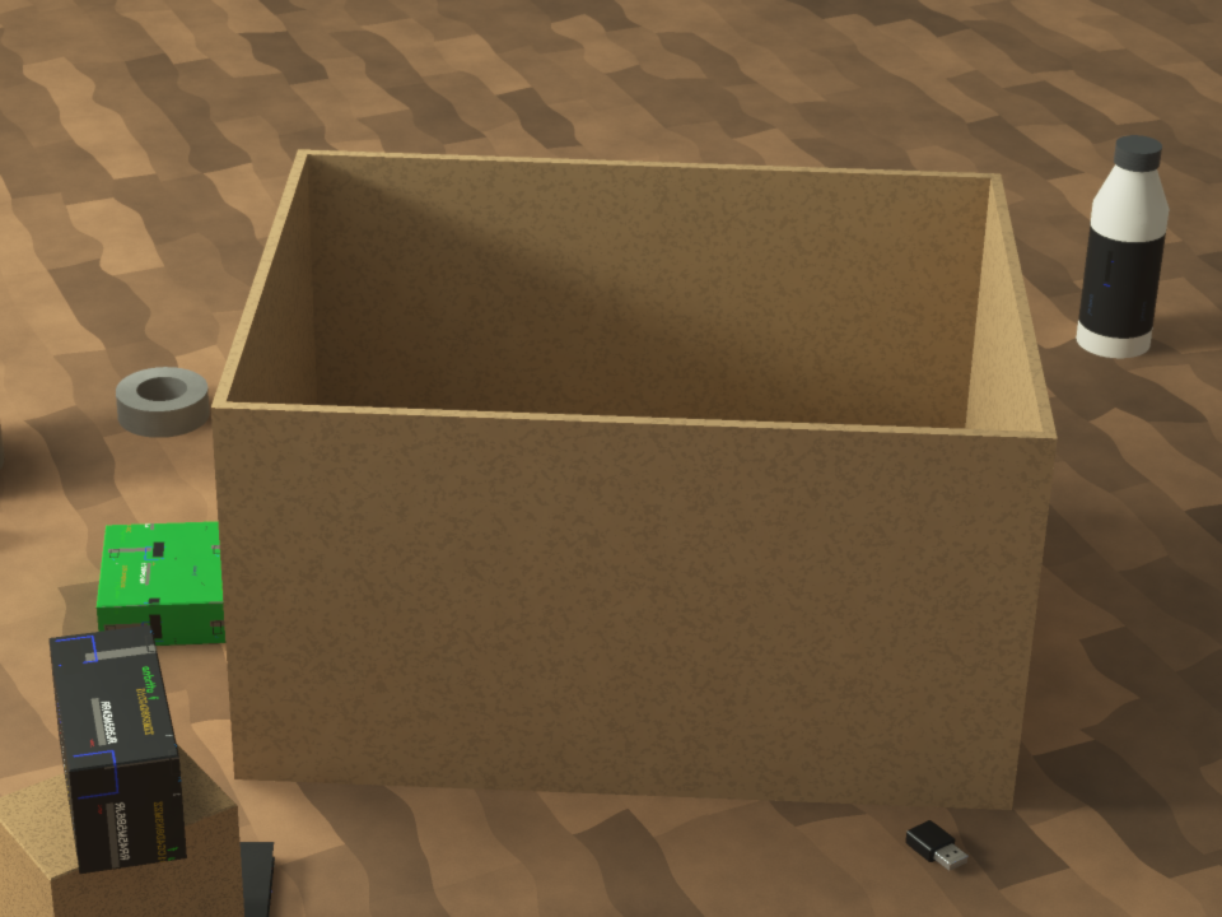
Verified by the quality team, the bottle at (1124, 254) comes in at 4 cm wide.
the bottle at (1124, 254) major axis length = 12.6 cm
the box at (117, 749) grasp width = 3.9 cm
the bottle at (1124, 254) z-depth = 146.3 cm
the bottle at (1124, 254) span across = 4 cm
